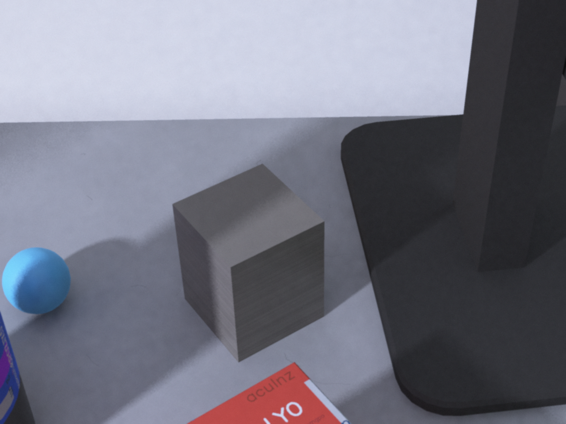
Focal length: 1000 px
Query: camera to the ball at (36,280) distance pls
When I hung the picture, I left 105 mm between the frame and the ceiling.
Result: 500 mm
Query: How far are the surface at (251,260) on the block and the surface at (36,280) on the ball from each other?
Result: 118 mm
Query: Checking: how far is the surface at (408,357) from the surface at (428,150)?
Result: 161 mm
